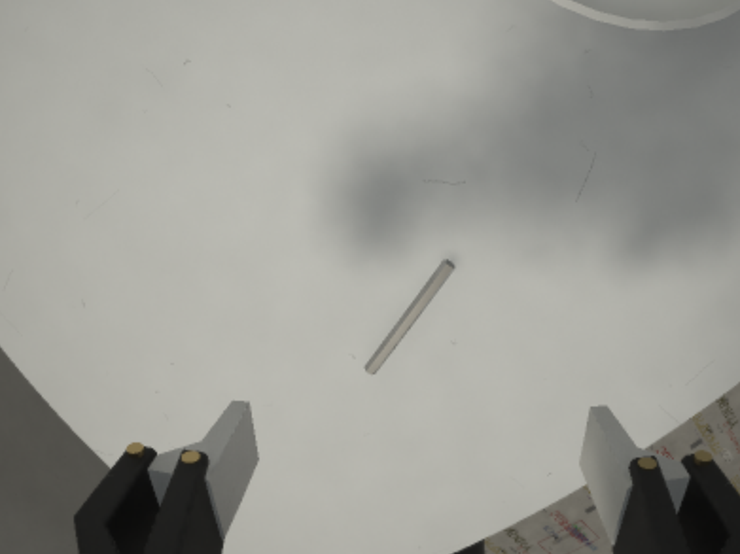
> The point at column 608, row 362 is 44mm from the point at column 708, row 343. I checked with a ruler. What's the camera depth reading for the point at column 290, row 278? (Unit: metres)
about 0.196 m
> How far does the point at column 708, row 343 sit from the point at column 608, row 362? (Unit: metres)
0.044 m
